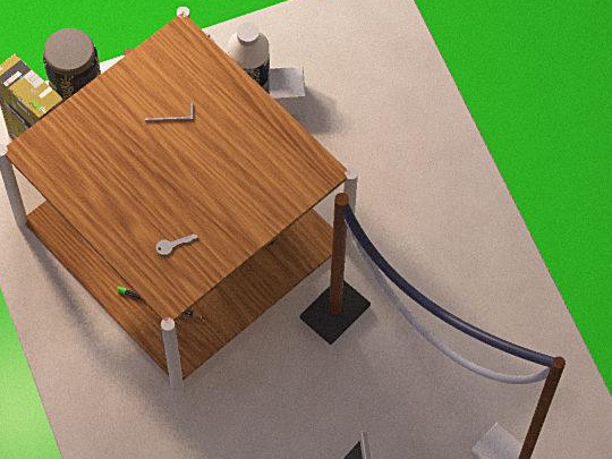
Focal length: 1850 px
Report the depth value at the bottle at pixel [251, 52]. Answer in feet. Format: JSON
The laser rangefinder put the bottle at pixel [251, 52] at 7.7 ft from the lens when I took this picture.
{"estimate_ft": 7.7}
